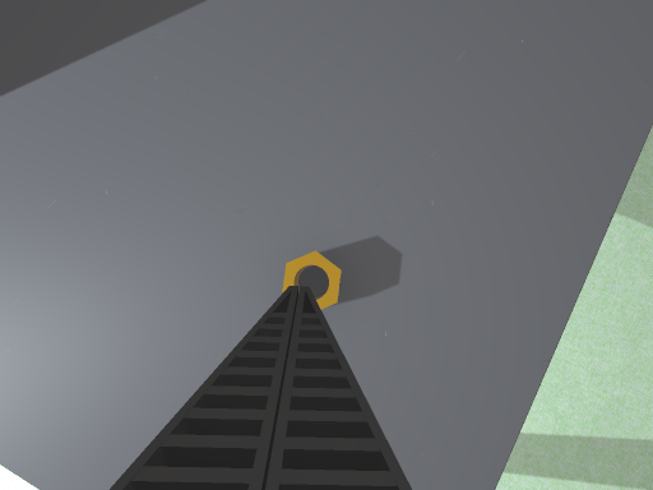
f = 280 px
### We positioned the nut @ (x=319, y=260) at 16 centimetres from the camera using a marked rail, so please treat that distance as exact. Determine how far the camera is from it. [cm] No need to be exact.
16 centimetres.

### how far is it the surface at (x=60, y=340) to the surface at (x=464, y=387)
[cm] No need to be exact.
25 centimetres.

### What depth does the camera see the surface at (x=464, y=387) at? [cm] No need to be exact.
17 centimetres.

